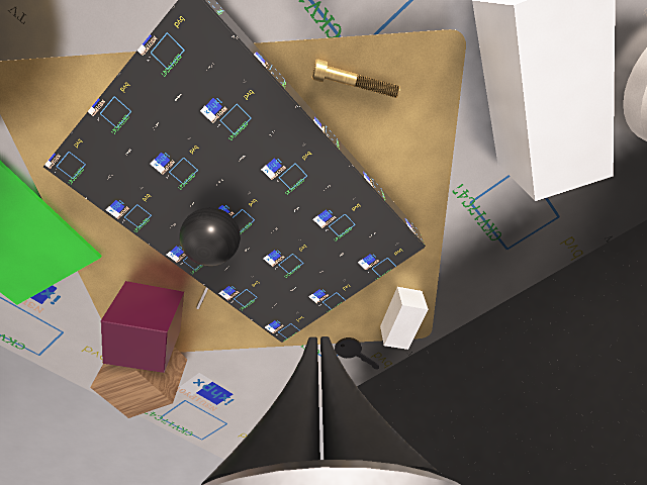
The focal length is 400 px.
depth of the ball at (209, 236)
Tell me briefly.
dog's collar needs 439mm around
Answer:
254mm from the camera.
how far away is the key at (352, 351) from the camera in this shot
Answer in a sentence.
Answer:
Its depth is about 397mm.
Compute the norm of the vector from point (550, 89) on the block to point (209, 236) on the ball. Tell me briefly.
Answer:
210mm or so.
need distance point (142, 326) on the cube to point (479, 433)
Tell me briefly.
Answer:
Close to 518mm.
